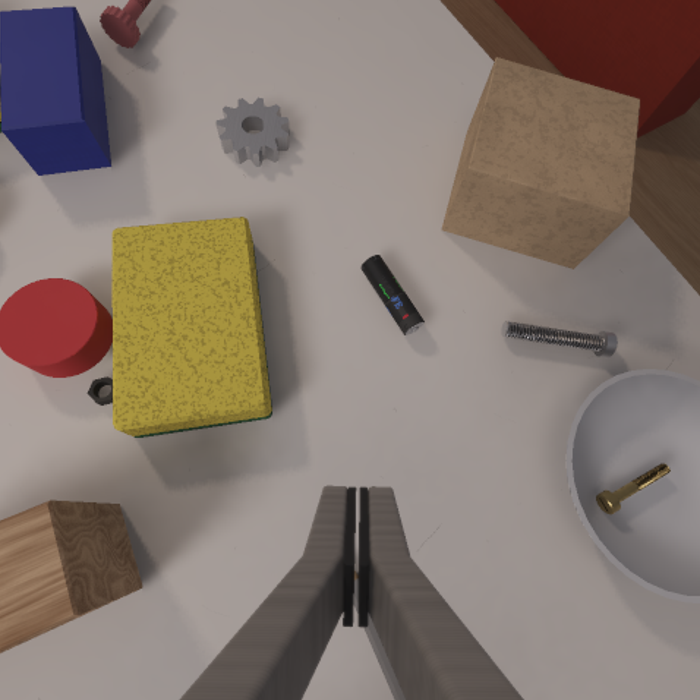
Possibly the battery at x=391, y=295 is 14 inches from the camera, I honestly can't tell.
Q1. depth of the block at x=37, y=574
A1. 6.5 inches.

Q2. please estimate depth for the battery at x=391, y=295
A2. 10.7 inches.

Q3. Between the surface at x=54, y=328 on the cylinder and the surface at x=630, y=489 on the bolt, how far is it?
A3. 12.2 inches.

